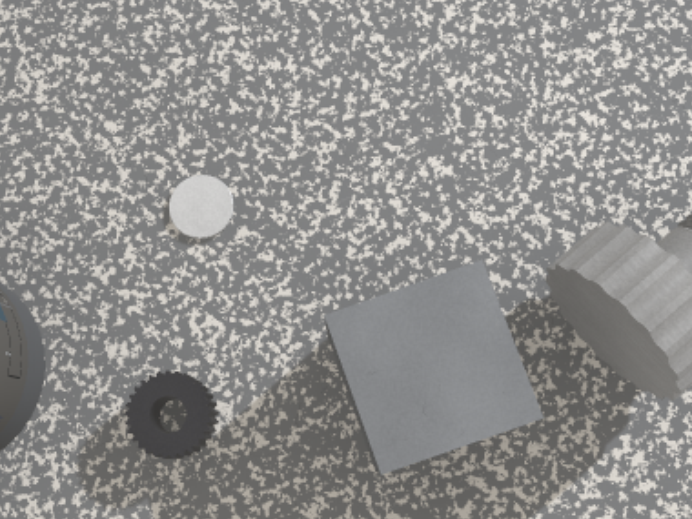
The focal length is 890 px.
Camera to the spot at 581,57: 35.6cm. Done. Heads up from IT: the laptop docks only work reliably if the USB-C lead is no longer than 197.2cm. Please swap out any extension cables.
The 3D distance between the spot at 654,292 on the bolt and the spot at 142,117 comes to 20.1cm.
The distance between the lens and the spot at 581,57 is 35.6cm.
